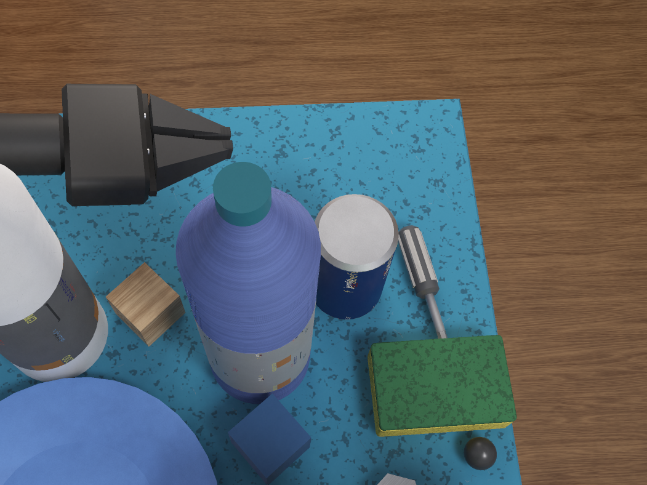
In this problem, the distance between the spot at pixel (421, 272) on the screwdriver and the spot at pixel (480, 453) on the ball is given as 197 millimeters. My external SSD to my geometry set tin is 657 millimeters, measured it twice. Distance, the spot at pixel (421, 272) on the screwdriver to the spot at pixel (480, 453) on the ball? Straight-line distance, the spot at pixel (421, 272) on the screwdriver to the spot at pixel (480, 453) on the ball: 197 millimeters.
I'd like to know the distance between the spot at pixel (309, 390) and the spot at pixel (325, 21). The segment joining the spot at pixel (309, 390) and the spot at pixel (325, 21) has a length of 1644 millimeters.
